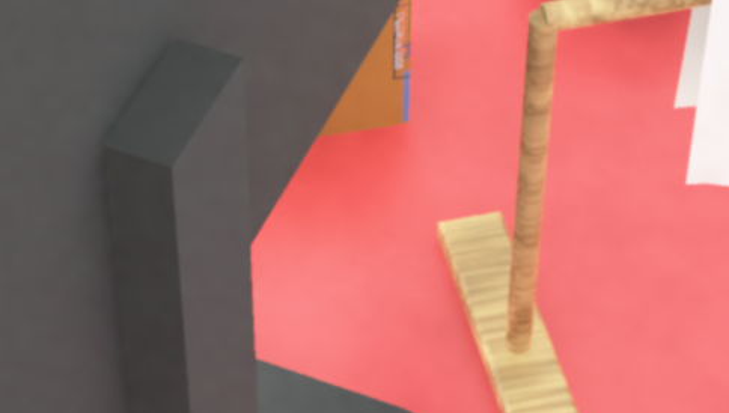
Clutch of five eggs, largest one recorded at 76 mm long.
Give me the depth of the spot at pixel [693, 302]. 1128 mm
